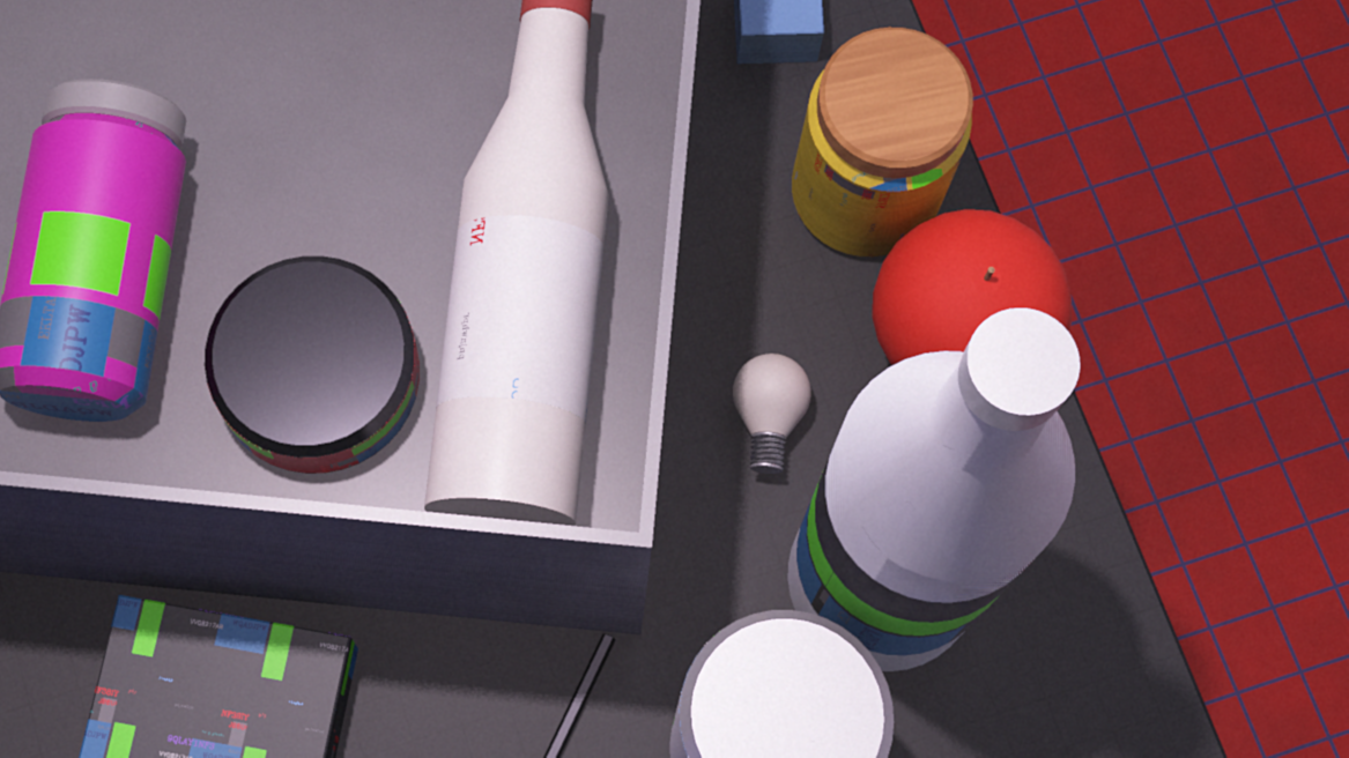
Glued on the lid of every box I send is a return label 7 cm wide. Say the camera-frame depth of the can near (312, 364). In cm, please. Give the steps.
Actual size ≈ 8.4 cm
Opposite edges: (221, 415), (405, 313)
Size in pixels = √((405 - 221)² + (415 - 313)²) = 210 px
Focal length ≈ 2150 px
Depth = focal length × actual size / size in pixels = 2150 × 8.4 / 210 = 86.0 cm
